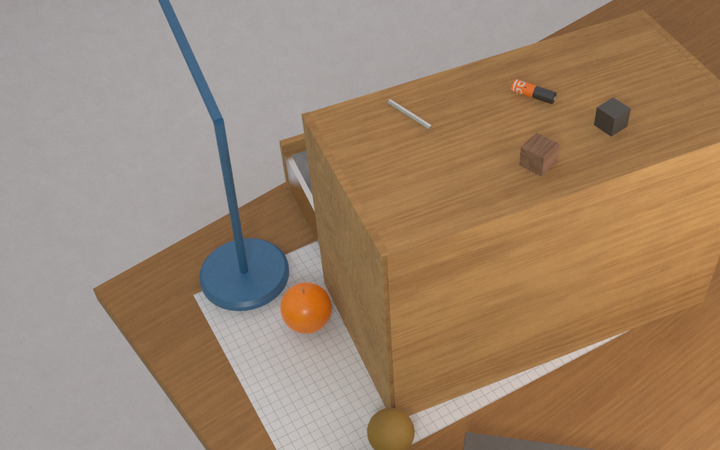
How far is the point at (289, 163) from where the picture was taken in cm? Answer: 134.3
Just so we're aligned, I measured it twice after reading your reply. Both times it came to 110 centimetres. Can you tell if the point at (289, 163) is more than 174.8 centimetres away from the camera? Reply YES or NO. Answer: NO
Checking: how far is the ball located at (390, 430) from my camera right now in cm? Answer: 87.8
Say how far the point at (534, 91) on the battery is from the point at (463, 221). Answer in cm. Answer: 16.9
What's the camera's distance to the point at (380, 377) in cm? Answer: 92
